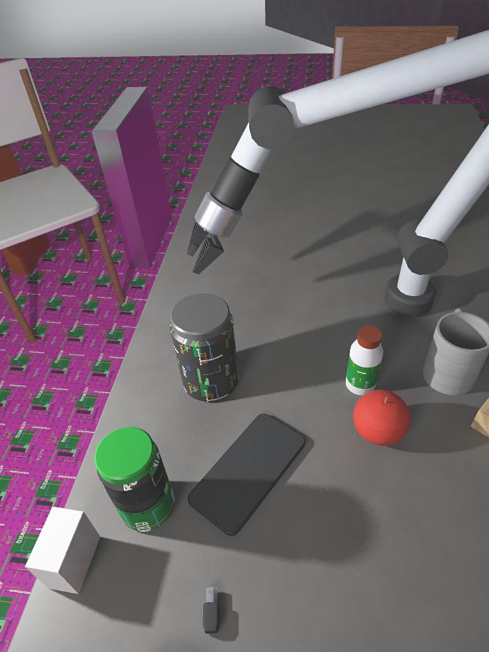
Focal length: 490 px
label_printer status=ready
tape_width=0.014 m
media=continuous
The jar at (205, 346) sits 0.61 m from the camera.
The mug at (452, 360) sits 0.64 m from the camera.
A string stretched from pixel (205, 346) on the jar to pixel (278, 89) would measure 0.359 m.
